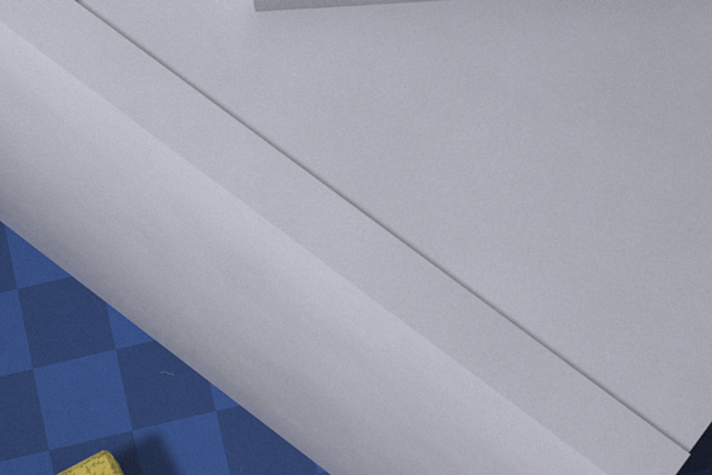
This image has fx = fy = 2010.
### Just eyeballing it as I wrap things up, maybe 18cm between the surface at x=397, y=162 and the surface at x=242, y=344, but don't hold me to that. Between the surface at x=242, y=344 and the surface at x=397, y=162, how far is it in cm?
Looks like 19.9cm.

